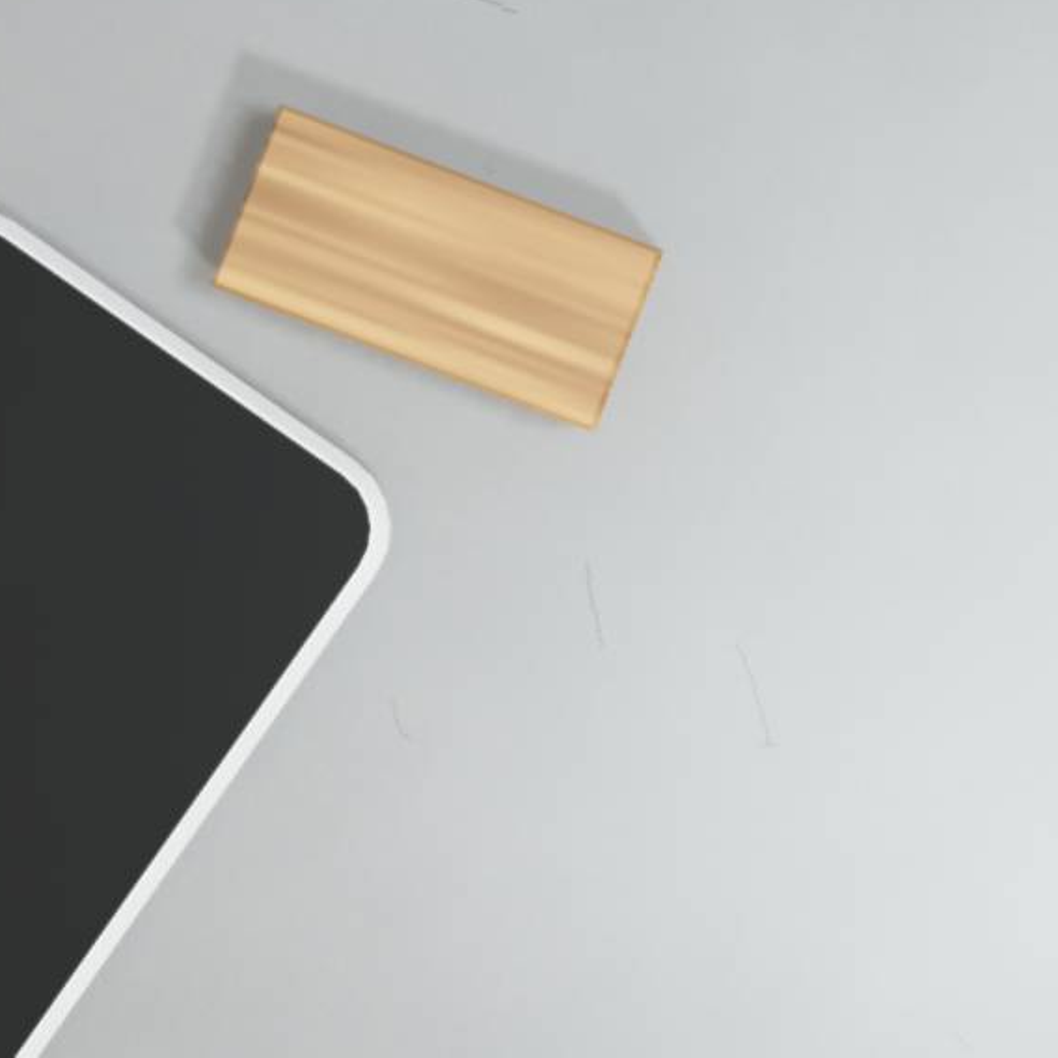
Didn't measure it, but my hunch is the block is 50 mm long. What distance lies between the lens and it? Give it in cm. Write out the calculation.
Actual span ≈ 4.6 cm
Edges: (246, 194), (629, 341)
Apparent span = √((629 - 246)² + (341 - 194)²) = 410 px
Focal length ≈ 3140 px
Depth = focal length · actual span / apparent span = 3140 · 4.6 / 410 = 35.2 cm
